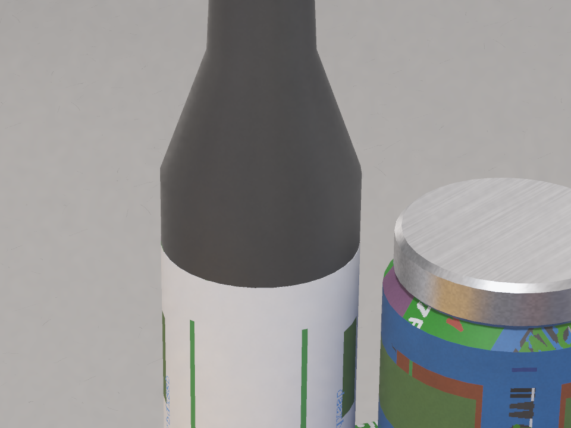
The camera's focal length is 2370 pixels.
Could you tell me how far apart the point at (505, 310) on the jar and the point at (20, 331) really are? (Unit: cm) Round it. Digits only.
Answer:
190
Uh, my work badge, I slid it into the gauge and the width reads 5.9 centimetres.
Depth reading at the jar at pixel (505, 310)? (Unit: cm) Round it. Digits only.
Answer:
68
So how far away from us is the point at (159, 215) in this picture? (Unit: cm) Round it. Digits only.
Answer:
278
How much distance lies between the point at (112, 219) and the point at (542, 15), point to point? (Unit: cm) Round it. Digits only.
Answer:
83
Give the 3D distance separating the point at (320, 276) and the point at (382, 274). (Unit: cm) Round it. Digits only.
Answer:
197
